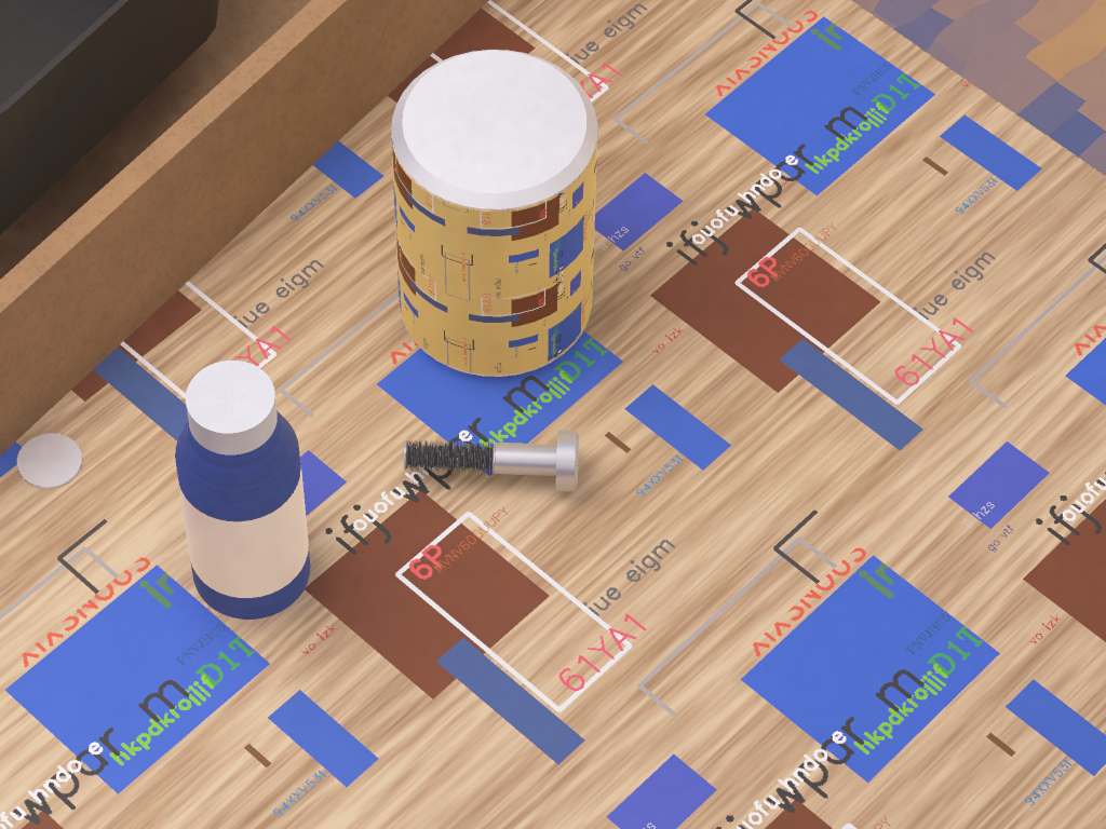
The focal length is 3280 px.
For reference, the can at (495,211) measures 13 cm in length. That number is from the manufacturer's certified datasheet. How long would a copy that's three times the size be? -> That would be 39 cm.
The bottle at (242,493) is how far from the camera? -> 114.9 cm from the camera.
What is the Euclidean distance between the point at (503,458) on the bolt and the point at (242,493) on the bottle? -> I get 12.7 cm.
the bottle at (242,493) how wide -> 4.3 cm wide.
